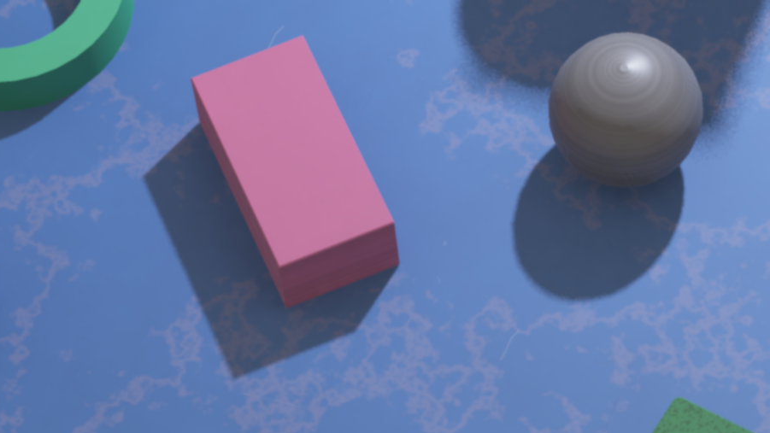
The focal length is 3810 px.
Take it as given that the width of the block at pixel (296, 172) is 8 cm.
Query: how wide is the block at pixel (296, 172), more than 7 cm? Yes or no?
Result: yes
